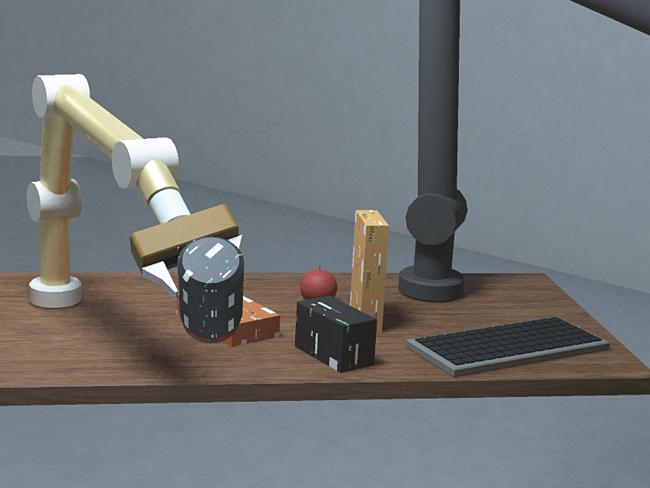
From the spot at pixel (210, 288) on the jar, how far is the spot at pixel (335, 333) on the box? ~35 cm.
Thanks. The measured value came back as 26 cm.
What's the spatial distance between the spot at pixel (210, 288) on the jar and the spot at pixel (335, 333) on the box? 26 cm.
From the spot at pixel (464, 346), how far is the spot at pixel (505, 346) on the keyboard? ~5 cm.
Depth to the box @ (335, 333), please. ~126 cm.
